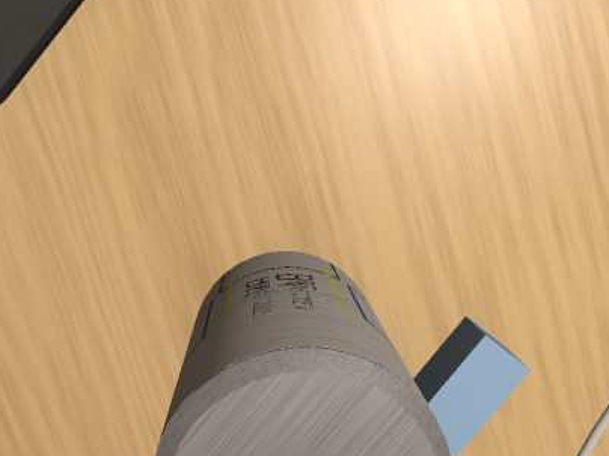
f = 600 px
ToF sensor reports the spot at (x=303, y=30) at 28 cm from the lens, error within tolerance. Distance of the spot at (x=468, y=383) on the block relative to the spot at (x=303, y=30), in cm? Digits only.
18.2

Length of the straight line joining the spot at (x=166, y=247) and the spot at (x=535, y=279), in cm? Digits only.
18.5

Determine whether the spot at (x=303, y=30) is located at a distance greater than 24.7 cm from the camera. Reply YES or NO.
YES

